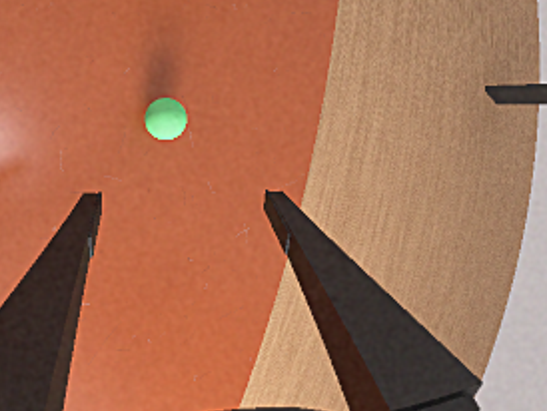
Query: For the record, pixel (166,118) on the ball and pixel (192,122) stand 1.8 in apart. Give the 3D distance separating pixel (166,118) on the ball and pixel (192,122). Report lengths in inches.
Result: 1.8 in
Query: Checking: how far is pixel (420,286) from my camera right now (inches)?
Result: around 95 in
